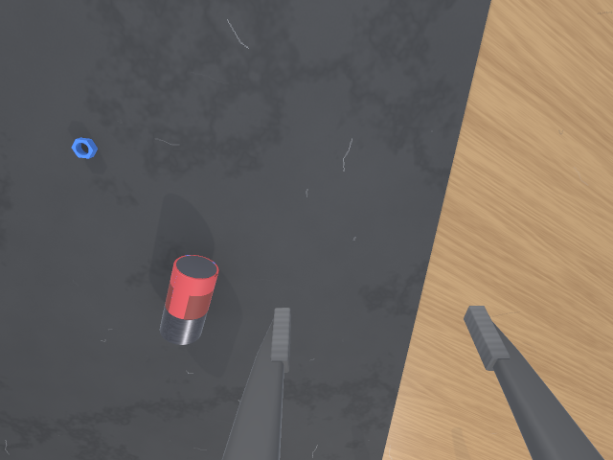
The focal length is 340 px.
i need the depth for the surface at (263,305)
23.1 cm
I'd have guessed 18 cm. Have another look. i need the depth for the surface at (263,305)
23.1 cm
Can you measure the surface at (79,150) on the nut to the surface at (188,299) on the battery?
9.9 cm
